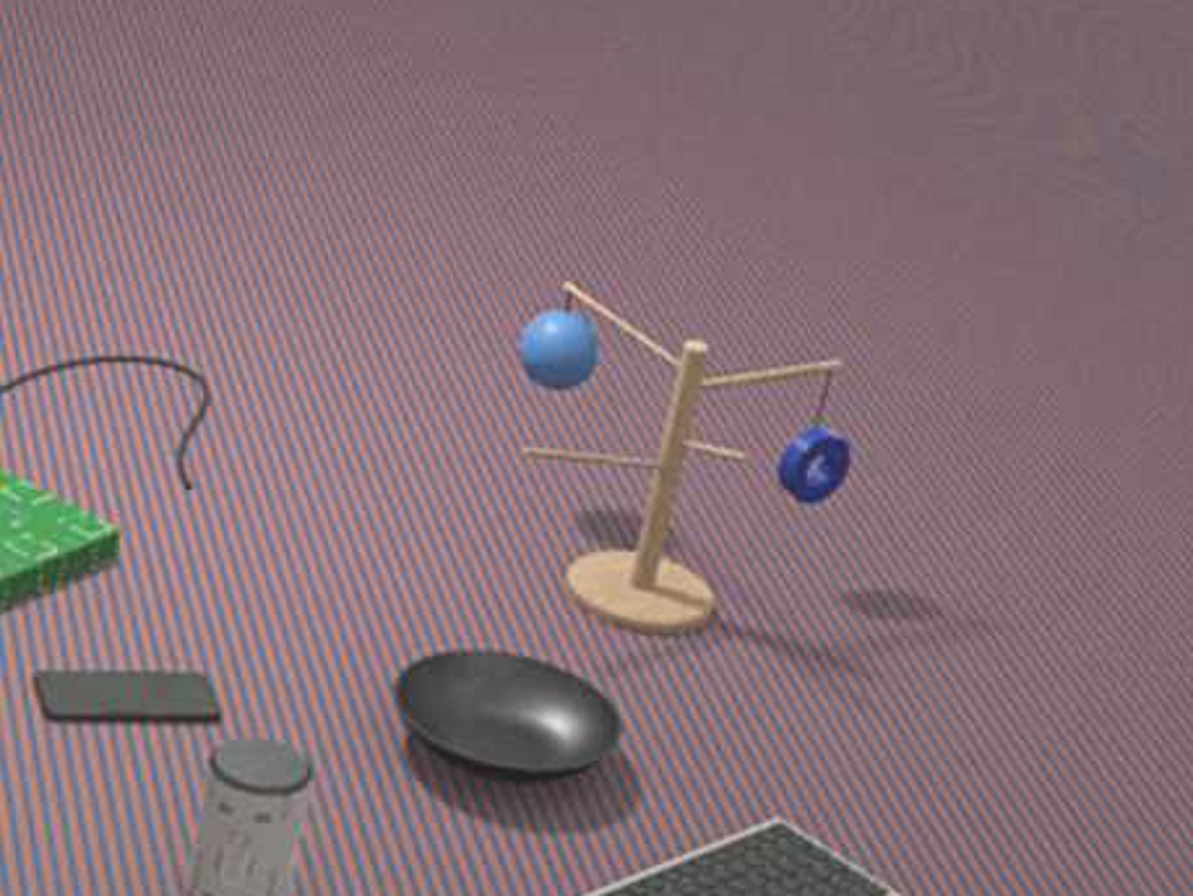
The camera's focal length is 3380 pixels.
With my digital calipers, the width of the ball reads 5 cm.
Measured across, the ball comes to 5 cm.
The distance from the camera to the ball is 215 cm.
